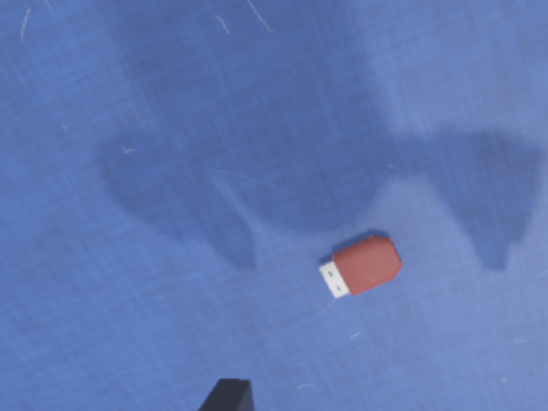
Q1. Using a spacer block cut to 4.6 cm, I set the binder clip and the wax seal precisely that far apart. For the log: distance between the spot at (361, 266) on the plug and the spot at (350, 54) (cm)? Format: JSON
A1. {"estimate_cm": 8.3}

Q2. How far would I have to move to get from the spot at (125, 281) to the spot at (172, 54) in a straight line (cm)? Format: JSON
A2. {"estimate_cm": 10.2}

